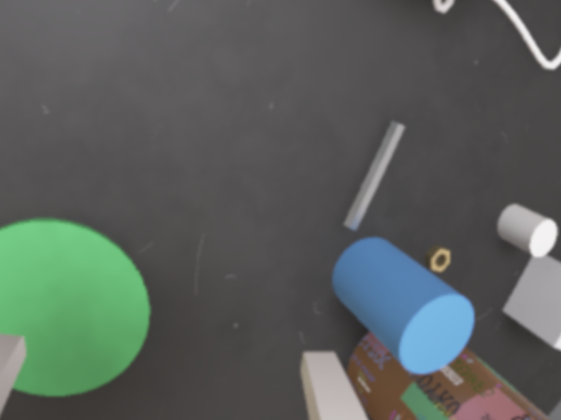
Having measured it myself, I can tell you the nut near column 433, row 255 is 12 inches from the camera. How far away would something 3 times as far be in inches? 36 inches
